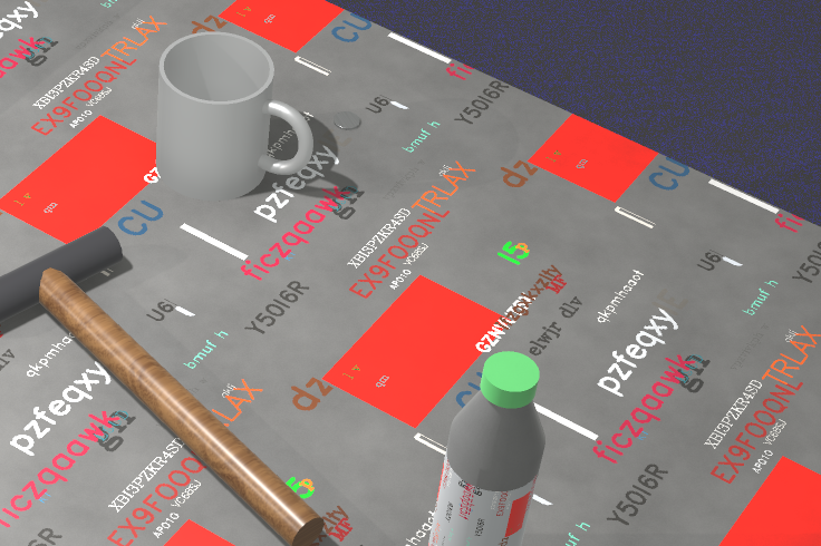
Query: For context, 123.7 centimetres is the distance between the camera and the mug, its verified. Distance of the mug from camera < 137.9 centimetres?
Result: yes
